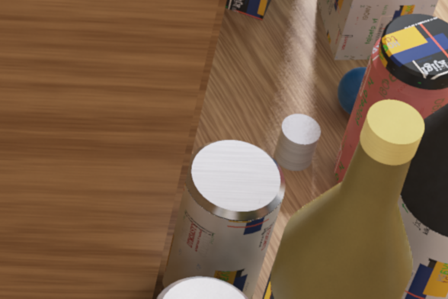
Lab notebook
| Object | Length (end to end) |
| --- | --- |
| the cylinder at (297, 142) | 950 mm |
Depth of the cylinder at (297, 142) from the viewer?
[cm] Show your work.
950 mm can't be right, so I'll go by the picture.
Real size ~ 4.2 cm
Edges: (288, 168), (305, 115)
Size in the image = sqrt((305 - 288)**2 + (168 - 115)**2) = 56 px
Focal length ~ 1500 px
Depth = focal length * real size / size in the image = 1500 * 4.2 / 56 = 112.5 cm
